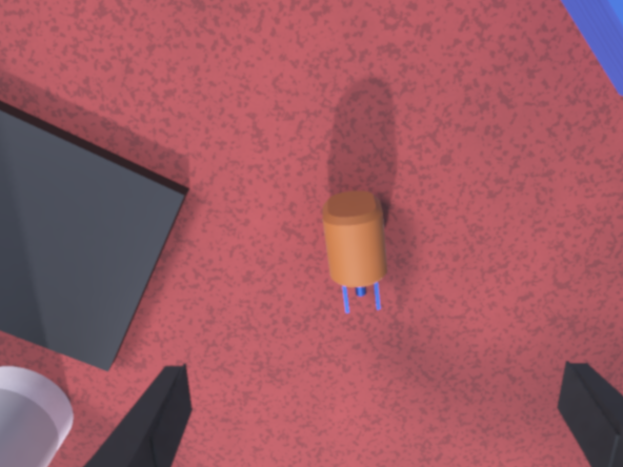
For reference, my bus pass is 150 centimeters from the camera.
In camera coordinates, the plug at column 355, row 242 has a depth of 18.6 centimeters.
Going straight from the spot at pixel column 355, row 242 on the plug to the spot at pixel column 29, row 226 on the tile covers 13.4 centimeters.
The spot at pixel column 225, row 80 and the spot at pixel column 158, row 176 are 4.8 centimeters apart.
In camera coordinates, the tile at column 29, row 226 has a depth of 21.5 centimeters.
